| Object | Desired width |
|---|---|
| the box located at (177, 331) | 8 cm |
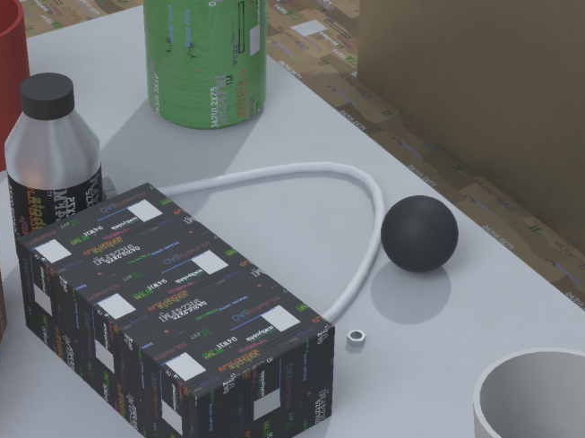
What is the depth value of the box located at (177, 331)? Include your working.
Actual size: about 10.9 cm
Edges: (105, 400), (241, 255)
Size in the image = sqrt((241 - 105)^2 + (400 - 255)^2) = 199 px
Focal length: about 1600 px
Distance = focal length * actual size / size in the image = 1600 * 10.9 / 199 = 87.6 cm
